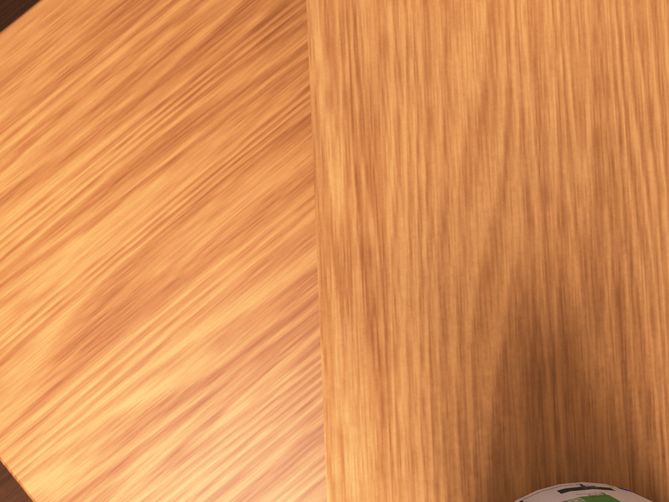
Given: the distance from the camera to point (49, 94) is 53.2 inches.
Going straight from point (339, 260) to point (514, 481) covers 4.1 inches.
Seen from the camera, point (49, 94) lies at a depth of 53.2 inches.
